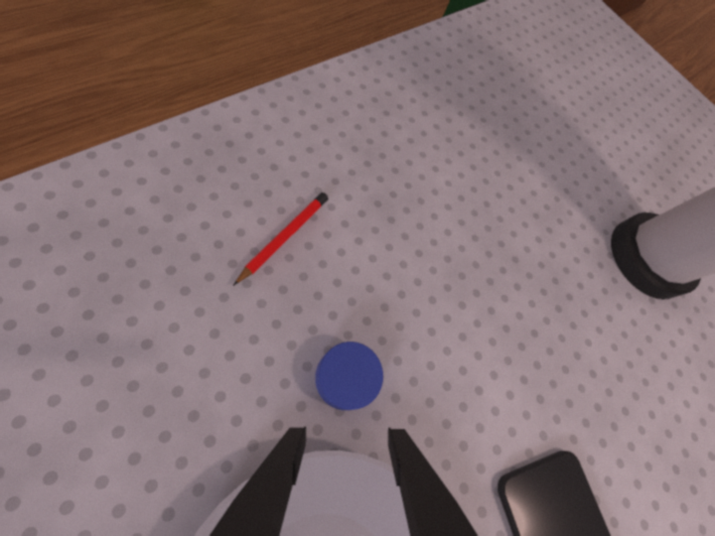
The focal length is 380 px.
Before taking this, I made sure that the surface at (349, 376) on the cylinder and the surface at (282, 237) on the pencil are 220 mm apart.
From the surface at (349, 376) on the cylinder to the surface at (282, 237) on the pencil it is 220 mm.
